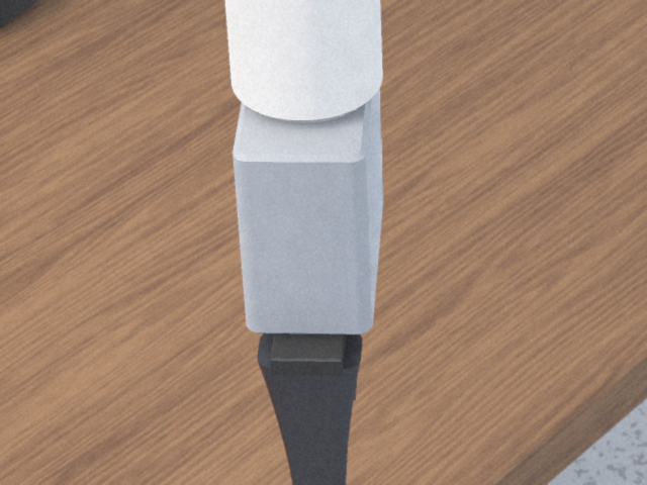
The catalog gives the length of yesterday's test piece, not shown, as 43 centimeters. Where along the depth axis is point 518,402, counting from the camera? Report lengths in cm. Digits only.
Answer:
91.7
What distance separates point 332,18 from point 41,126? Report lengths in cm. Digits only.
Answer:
46.6
